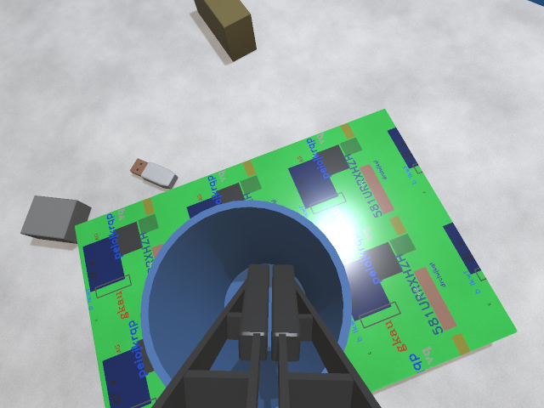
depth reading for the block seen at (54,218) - 23.5 centimeters
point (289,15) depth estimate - 30.2 centimeters
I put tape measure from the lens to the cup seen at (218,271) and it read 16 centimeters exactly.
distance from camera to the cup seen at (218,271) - 16 centimeters
